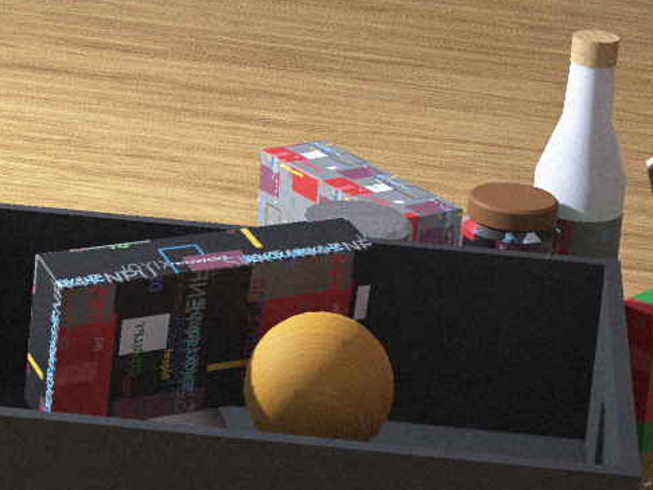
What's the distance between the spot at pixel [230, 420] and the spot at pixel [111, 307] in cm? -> 22.9 cm
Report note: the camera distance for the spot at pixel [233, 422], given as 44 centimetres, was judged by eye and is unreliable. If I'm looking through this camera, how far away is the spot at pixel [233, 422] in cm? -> 138.6 cm
